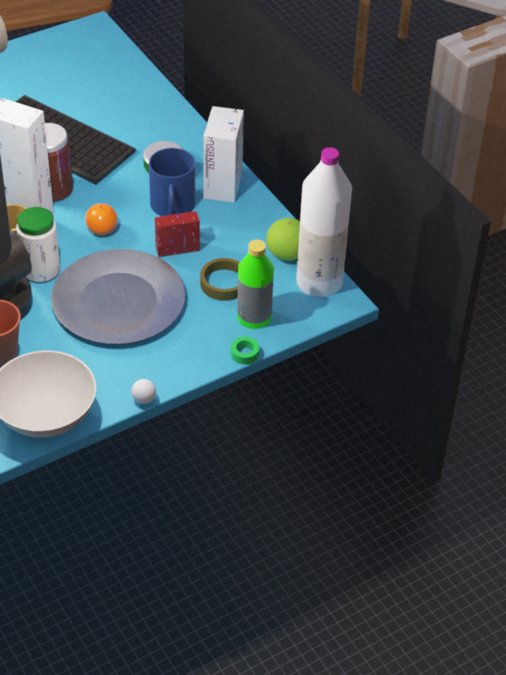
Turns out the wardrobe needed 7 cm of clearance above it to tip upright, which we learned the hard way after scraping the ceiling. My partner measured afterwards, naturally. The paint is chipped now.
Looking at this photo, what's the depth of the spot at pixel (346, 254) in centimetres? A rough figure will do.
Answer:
319 cm or so.
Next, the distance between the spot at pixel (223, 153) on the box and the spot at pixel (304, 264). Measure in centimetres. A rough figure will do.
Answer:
Roughly 30 cm.
